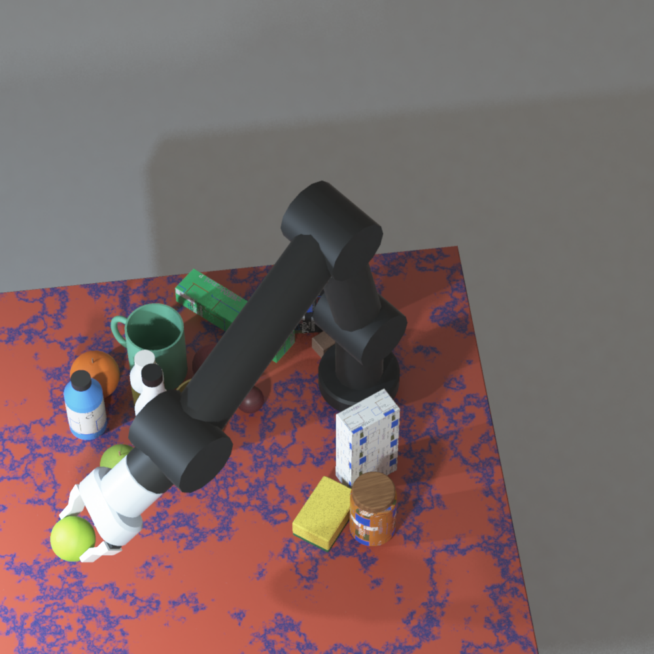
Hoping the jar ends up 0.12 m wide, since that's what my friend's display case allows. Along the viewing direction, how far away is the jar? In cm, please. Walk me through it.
True span ≈ 6.5 cm
Edge pixels: (350, 508), (395, 508)
Span in the image = 395 − 350 = 45 px
Focal length ≈ 2210 px
Distance from the camera = focal length × true span / span in the image = 2210 × 6.5 / 45 = 319.2 cm
